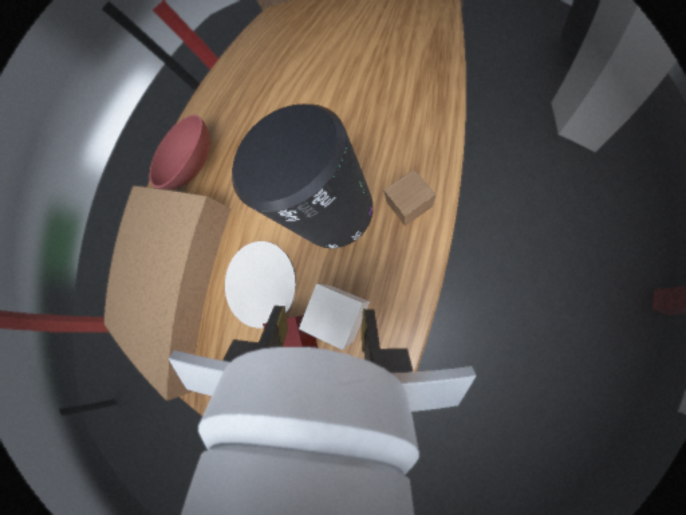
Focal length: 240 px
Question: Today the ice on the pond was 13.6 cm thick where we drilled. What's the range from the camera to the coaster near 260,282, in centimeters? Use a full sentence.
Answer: The distance from the camera to the coaster near 260,282 is 23 cm.

